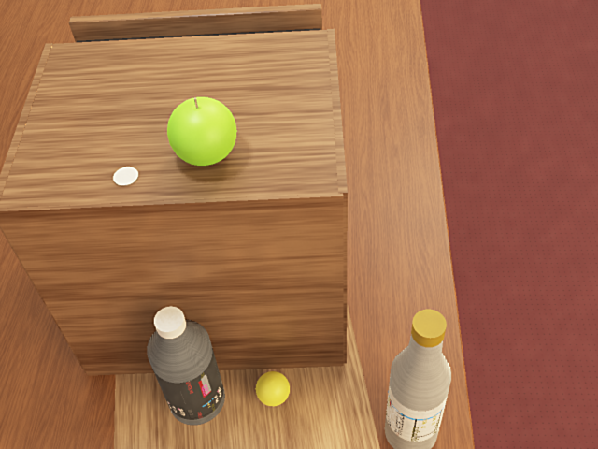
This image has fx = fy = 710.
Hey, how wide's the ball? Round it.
The ball: about 0.04 m.
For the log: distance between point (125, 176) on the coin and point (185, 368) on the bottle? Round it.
Somewhere around 0.21 m.
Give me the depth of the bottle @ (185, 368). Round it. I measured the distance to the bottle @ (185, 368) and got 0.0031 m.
Roughly 0.74 m. The 0.0031 m figure must have the wrong number or unit.
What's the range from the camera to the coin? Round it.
About 0.66 m from the camera.
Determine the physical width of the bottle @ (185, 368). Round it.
Roughly 0.06 m.
